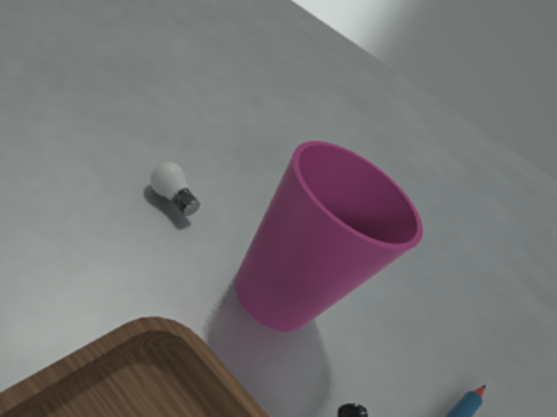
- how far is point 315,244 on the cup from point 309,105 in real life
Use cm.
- approximately 31.1 cm
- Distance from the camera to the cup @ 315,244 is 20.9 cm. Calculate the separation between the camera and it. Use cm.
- 20.9 cm
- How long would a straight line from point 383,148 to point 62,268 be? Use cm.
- approximately 39.4 cm
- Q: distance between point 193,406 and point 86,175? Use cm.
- approximately 15.1 cm
